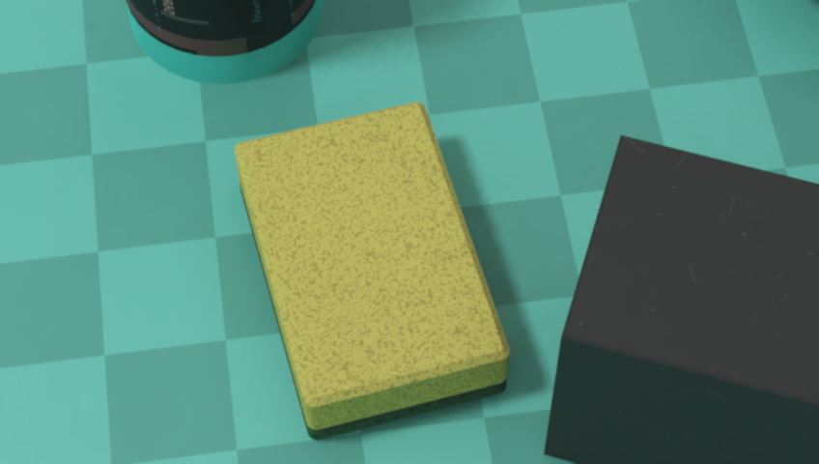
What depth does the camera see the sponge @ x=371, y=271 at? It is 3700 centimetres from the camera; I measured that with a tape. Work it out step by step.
3700 centimetres can't be right, so I'll go by the picture.
Real size ≈ 9.4 cm
Endpoints: (334, 121), (415, 415)
Size in pixels = √((415 − 334)² + (415 − 121)²) = 305 px
Focal length ≈ 1820 px
Distance from the camera = focal length × real size ÷ size in pixels = 1820 × 9.4 ÷ 305 = 56.1 cm
